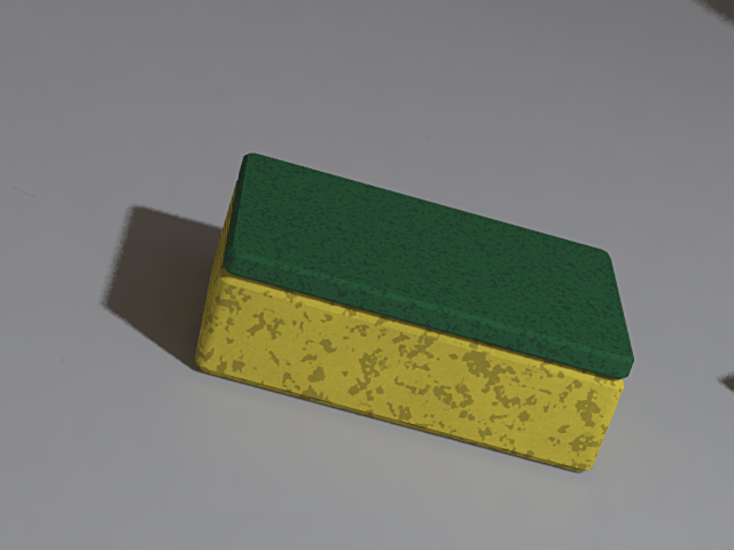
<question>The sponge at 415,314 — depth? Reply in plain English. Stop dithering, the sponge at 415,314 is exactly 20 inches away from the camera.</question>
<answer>Depth: 20 inches.</answer>
